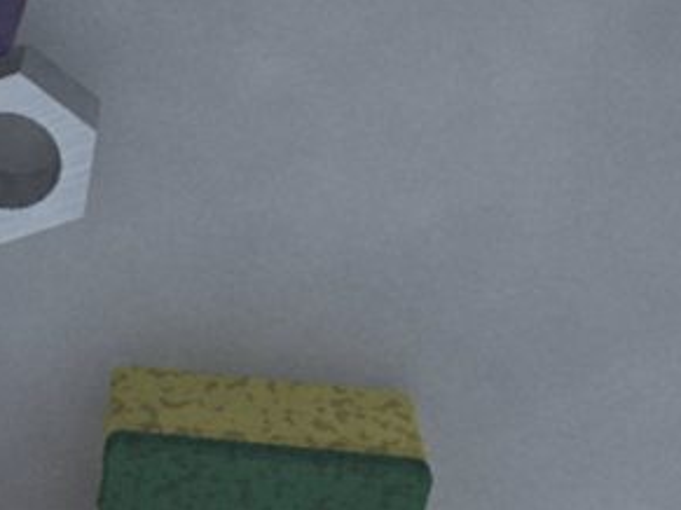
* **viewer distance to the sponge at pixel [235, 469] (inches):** 10.5
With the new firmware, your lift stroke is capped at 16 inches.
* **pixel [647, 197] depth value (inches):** 11.2
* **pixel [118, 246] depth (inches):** 10.8
